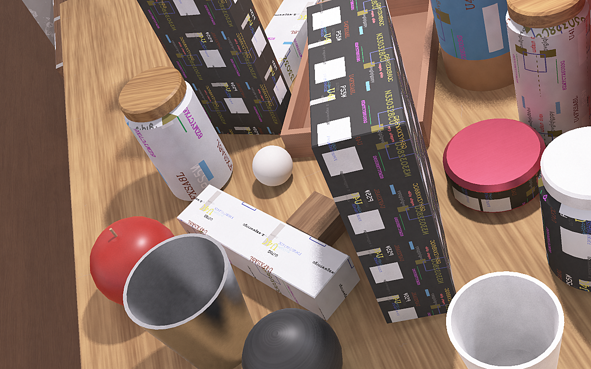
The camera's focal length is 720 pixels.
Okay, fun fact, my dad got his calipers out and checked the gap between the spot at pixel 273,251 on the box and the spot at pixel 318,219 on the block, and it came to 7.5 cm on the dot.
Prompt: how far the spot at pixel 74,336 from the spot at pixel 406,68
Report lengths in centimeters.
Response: 164.9 cm

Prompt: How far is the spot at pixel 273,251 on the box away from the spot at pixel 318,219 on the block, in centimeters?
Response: 7.5 cm

